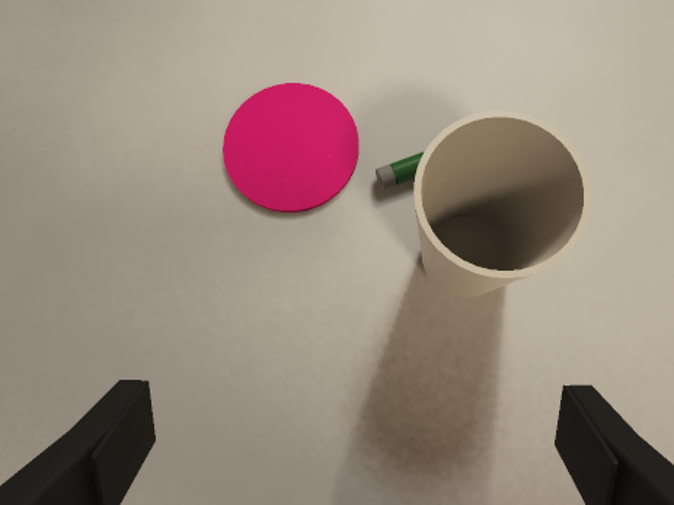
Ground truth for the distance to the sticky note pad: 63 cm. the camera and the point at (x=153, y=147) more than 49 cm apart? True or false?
False

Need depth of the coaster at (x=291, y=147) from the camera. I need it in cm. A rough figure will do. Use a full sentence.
In camera coordinates, the coaster at (x=291, y=147) has a depth of 37 cm.

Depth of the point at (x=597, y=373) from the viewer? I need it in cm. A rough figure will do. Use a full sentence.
The z-distance from the camera to the point at (x=597, y=373) is 33 cm.

